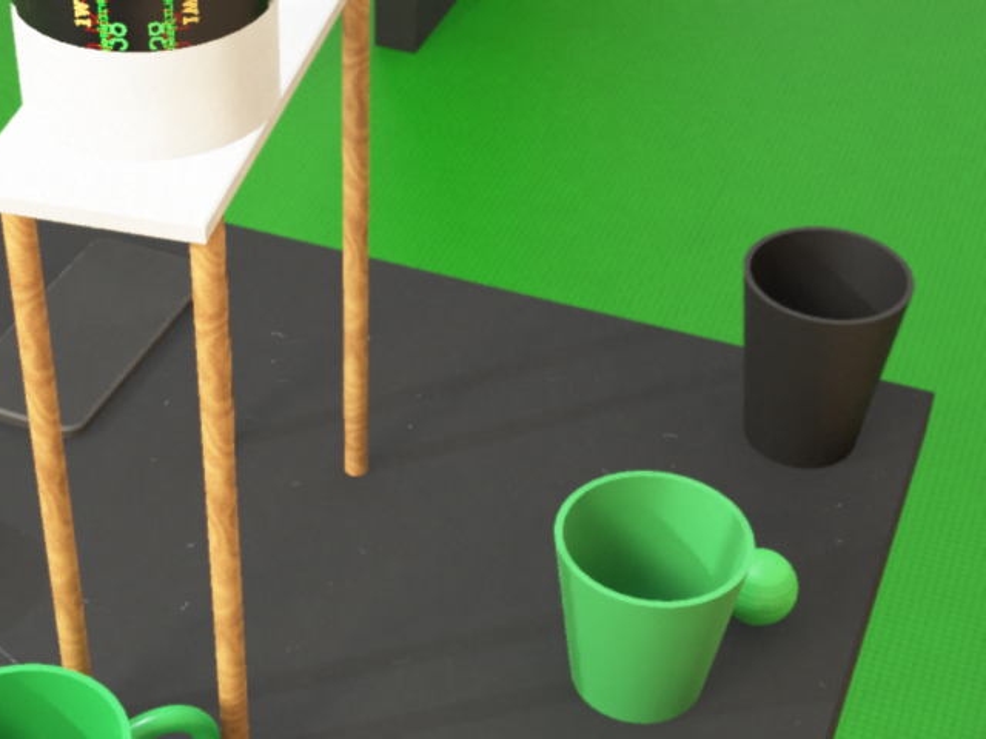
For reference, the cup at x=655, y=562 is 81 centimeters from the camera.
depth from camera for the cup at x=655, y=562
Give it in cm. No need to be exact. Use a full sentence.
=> Seen from the camera, the cup at x=655, y=562 lies at a depth of 81 centimeters.
